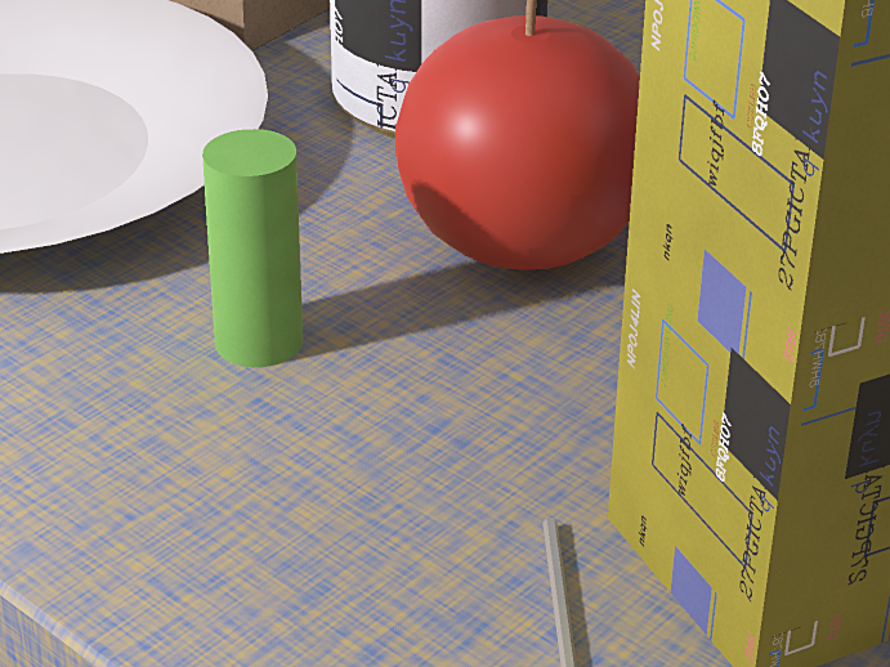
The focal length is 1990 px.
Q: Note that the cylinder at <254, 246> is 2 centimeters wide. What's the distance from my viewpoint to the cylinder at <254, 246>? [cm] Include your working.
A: True size = 2.0 cm (your figure)
Edges: (208, 251), (299, 245)
Size in the image = √((299 − 208)² + (251 − 245)²) = 91 px
Distance = focal length × true size / size in the image = 1990 × 2.0 / 91 = 43.7 cm
